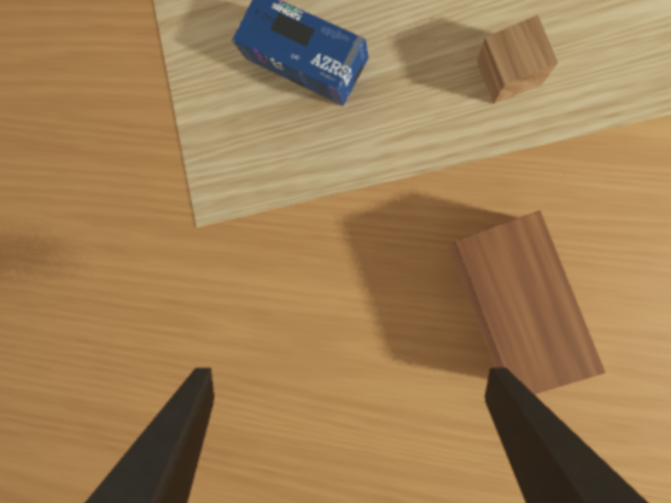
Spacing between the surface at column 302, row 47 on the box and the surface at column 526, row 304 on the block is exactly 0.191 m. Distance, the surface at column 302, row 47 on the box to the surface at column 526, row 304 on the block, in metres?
From what you told me, 0.191 m.

